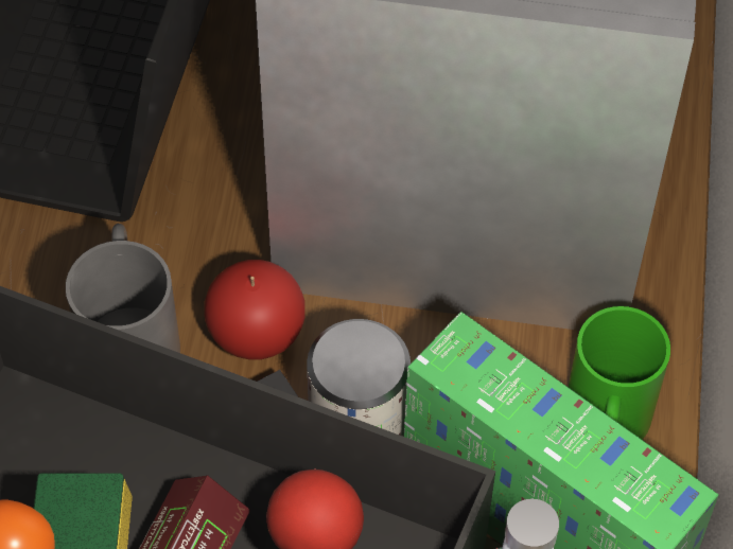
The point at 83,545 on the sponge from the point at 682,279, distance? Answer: 0.53 metres.
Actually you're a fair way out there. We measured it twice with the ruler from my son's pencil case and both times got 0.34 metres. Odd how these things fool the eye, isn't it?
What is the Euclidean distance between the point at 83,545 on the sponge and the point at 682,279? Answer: 0.34 metres.
